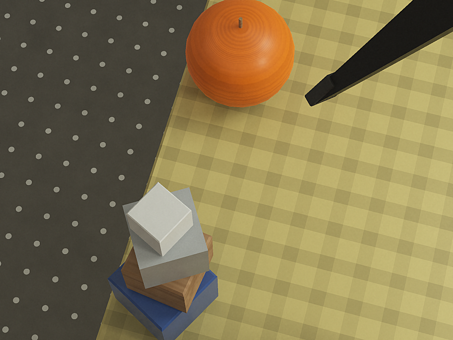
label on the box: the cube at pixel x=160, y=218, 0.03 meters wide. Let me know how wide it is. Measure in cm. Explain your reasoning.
Actual span ≈ 3.0 cm (from the question)
No estimate is needed, so the answer is 3.0 cm.
